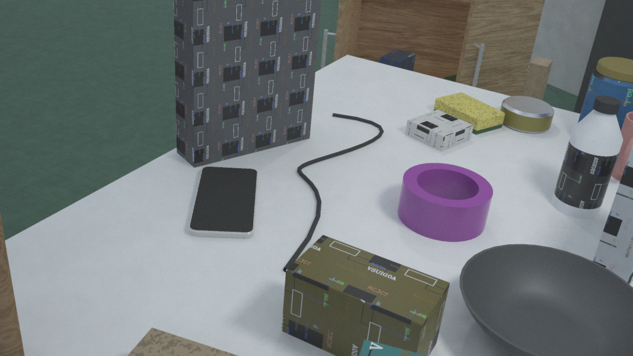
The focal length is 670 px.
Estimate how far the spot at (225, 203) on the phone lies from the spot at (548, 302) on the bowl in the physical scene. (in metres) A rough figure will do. Roughly 0.38m.
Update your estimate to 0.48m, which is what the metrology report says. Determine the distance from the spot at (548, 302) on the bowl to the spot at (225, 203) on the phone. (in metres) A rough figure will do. I get 0.48m.
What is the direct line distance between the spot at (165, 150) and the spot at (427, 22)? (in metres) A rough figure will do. It comes to 1.64m.
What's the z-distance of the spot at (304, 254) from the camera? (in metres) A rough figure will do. 0.78m.
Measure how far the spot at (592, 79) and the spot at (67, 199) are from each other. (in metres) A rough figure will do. Straight line: 2.54m.
